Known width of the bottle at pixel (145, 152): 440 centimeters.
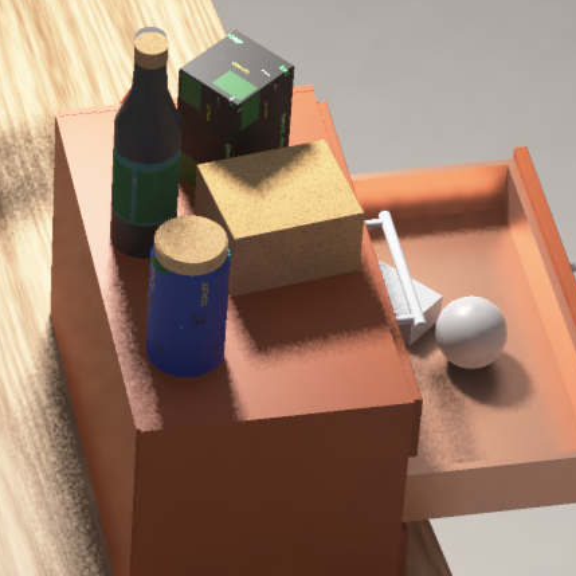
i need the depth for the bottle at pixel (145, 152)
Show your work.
440 centimeters can't be right, so I'll go by the picture.
Actual span ≈ 5.9 cm
Endpoints: (113, 144), (180, 146)
Span in pixels = √((180 - 113)² + (146 - 144)²) = 67 px
Focal length ≈ 4590 px
Depth = focal length · actual span / span in pixels = 4590 · 5.9 / 67 = 404.2 cm
